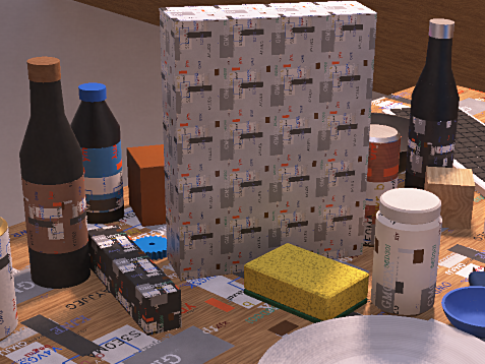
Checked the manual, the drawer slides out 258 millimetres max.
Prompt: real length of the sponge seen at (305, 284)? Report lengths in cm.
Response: 12.5

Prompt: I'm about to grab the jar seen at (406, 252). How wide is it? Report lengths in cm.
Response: 6.5

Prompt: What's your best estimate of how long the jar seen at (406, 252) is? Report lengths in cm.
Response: 12.8

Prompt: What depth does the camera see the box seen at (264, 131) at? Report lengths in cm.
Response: 105.7

